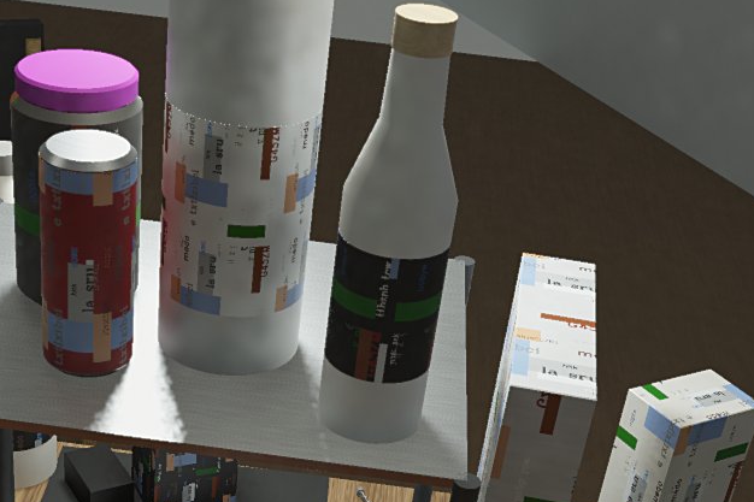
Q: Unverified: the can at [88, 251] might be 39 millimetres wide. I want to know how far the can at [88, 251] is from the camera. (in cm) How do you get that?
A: Actual span ≈ 5.1 cm
Edges: (41, 254), (134, 254)
Span in the image = 134 - 41 = 93 px
Focal length ≈ 1290 px
Depth = focal length · actual span / span in the image = 1290 · 5.1 / 93 = 70.7 cm
